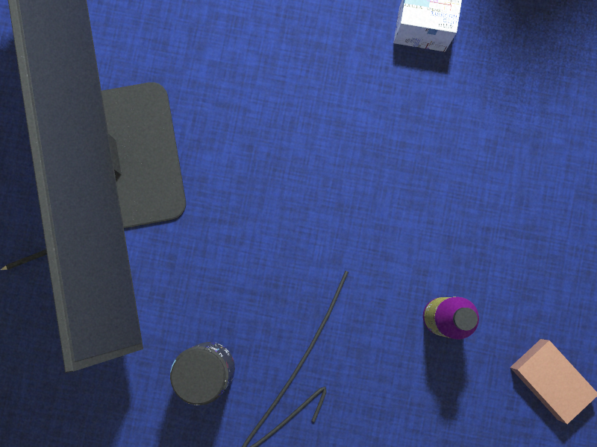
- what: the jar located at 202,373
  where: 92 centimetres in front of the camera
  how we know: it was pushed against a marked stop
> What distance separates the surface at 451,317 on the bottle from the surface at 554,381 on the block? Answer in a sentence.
I get 18.9 centimetres.
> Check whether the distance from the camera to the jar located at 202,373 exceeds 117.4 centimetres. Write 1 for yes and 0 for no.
0
